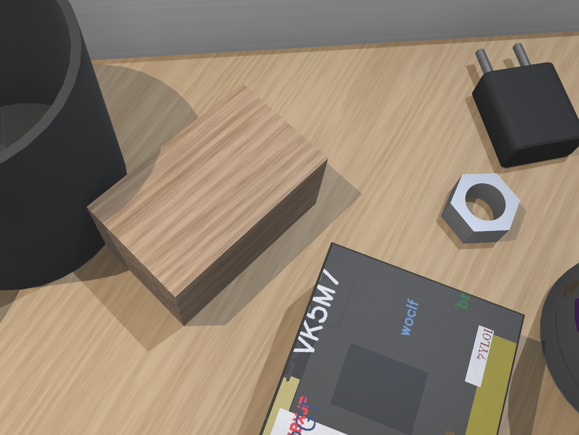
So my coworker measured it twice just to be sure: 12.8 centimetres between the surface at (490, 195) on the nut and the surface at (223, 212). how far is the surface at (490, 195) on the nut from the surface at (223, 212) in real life 12.8 centimetres
